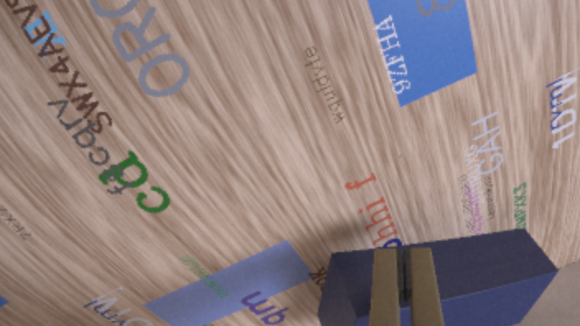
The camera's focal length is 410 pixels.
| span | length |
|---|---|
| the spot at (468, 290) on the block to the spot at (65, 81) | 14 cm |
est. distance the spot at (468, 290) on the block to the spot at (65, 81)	14 cm.
